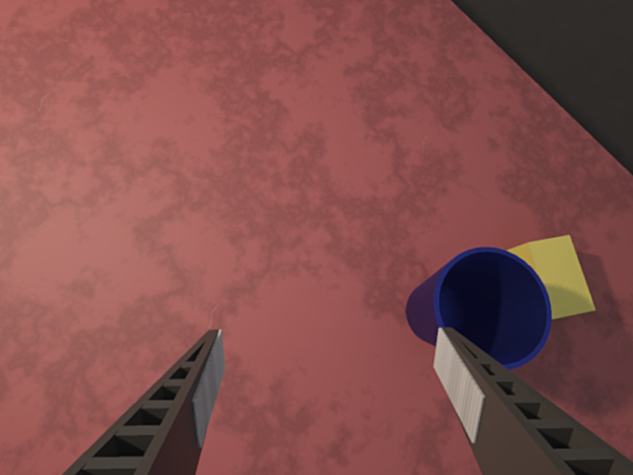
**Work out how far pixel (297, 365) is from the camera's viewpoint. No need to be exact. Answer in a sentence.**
The camera depth at pixel (297, 365) is 27 centimetres.

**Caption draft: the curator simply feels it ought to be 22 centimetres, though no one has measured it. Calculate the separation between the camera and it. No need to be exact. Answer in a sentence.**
In camera coordinates, pixel (297, 365) has a depth of 27 centimetres.

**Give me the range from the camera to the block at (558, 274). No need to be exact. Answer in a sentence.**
Along the camera's viewing axis, the block at (558, 274) is 27 centimetres out.

